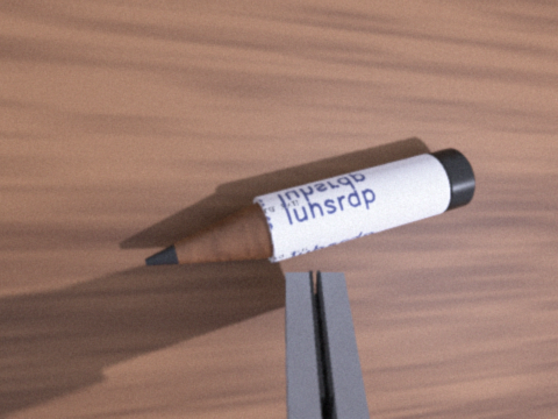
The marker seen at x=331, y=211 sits 12.7 centimeters from the camera.
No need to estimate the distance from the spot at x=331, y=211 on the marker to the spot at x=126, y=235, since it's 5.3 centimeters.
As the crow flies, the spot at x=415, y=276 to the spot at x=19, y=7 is 12.9 centimeters.
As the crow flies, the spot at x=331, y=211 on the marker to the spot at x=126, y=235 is 5.3 centimeters.
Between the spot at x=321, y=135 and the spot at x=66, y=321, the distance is 8.3 centimeters.
